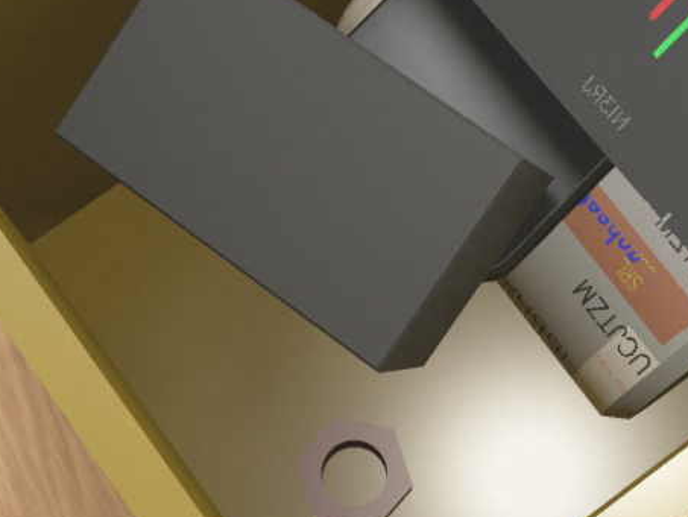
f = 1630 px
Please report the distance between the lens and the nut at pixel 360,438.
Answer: 50.8 centimetres
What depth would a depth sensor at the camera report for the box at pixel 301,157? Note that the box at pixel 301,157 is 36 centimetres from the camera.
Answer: 36 centimetres
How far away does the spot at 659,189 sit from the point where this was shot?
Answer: 36 centimetres
